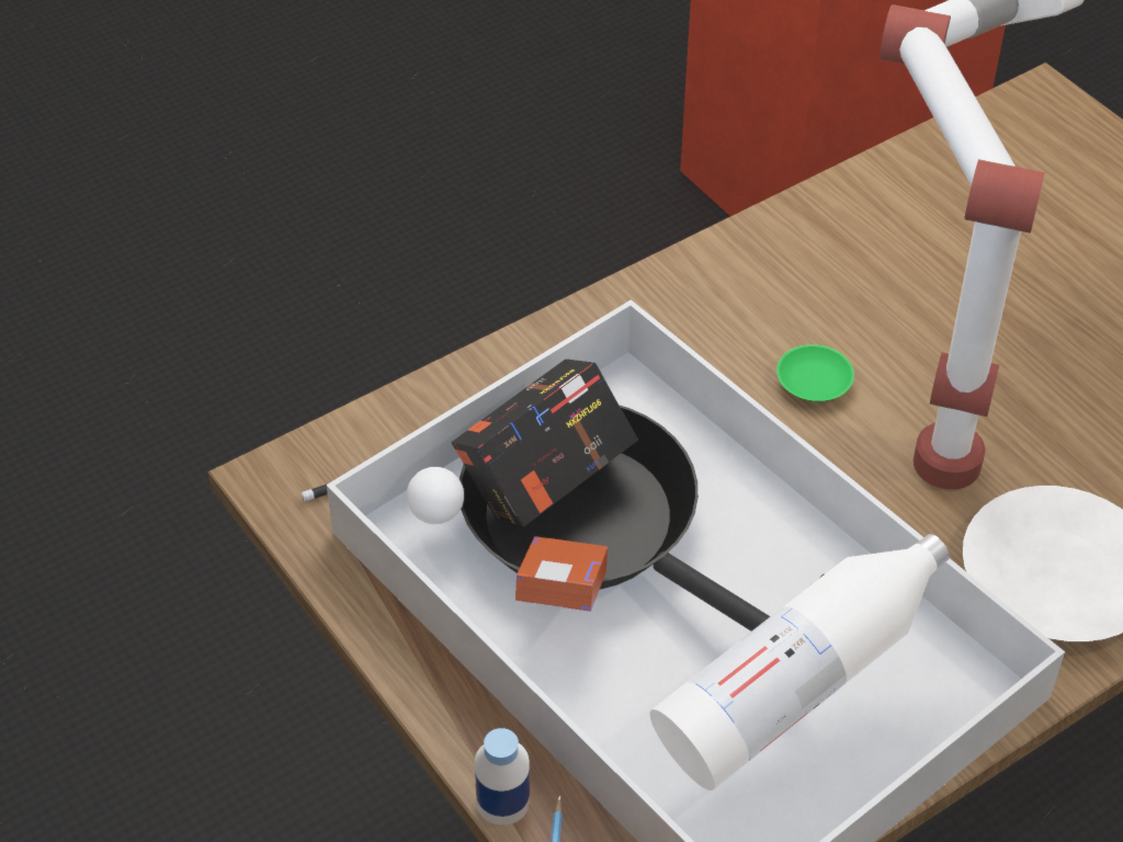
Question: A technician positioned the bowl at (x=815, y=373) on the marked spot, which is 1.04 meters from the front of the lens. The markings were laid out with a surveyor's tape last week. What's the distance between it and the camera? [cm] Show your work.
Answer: Distance = 104.0 cm, as given
So the depth is 104.0 cm.
